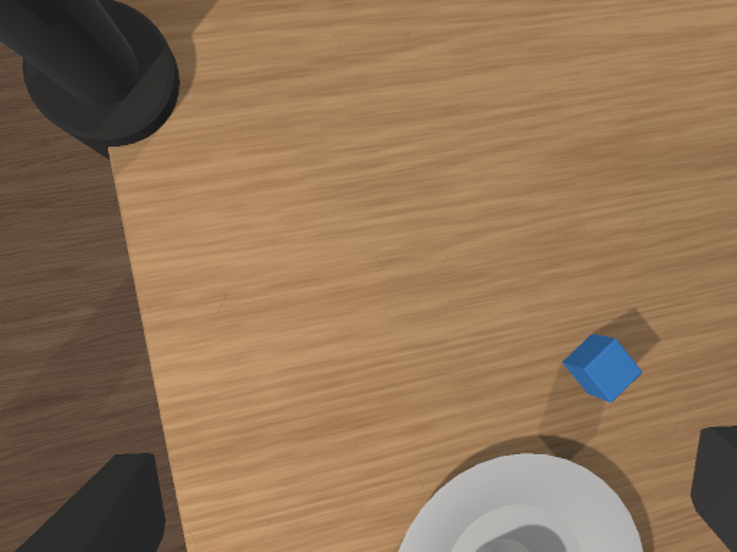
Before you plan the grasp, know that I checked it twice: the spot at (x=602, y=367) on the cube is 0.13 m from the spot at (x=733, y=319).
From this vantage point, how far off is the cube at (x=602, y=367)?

0.337 m

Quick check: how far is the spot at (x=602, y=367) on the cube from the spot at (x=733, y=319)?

0.13 m

